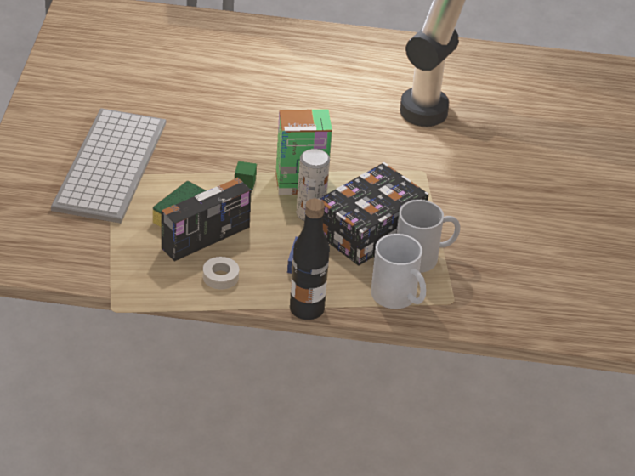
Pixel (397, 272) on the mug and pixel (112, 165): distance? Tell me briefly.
I get 0.61 m.

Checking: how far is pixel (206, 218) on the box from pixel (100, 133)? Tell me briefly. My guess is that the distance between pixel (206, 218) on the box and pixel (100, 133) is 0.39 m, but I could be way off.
Roughly 0.36 m in a straight line.

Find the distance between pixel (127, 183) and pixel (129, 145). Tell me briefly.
The distance is about 0.11 m.

